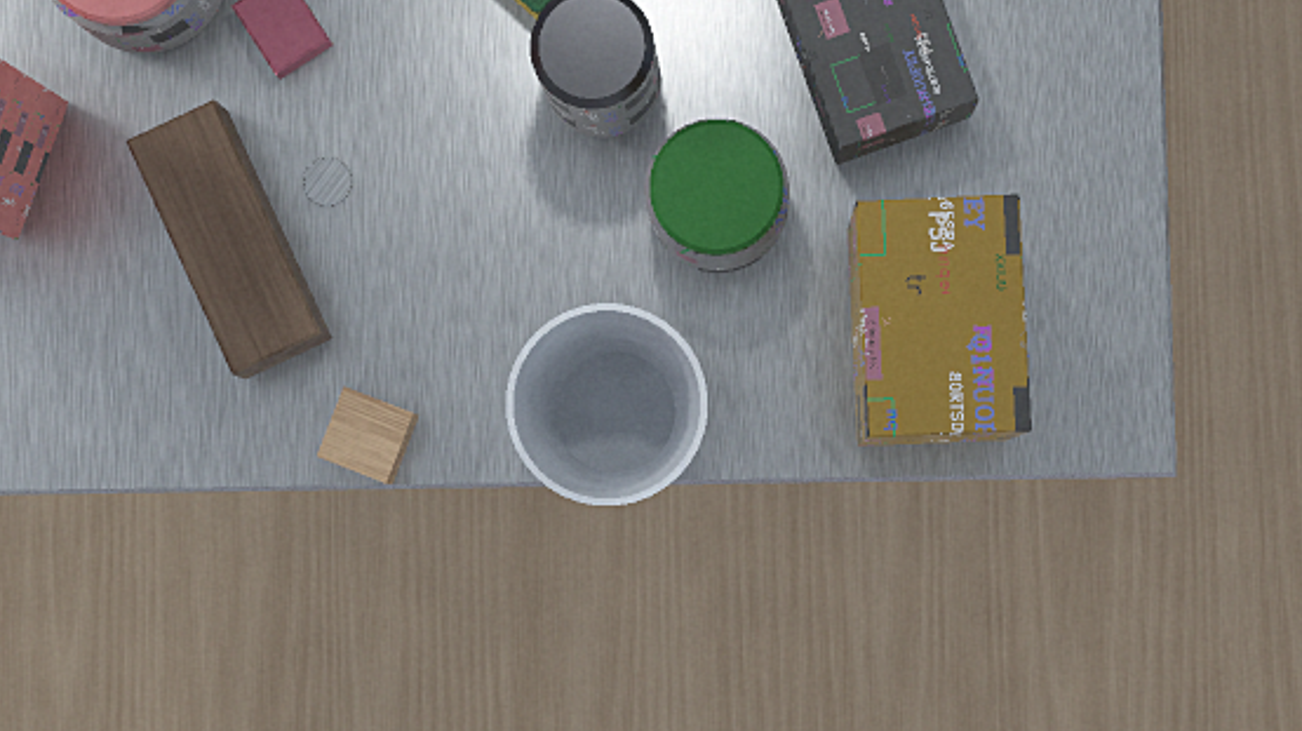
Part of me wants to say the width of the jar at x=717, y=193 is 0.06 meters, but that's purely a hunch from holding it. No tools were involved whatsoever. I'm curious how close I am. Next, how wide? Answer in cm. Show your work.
Depth ≈ 179.0 cm
Edge pixels: (645, 195), (788, 195)
Size in the image = 788 - 645 = 143 px
Focal length ≈ 4160 px
Physical size = depth * size in the image / focal length = 179.0 * 143 / 4160 = 6.2 cm
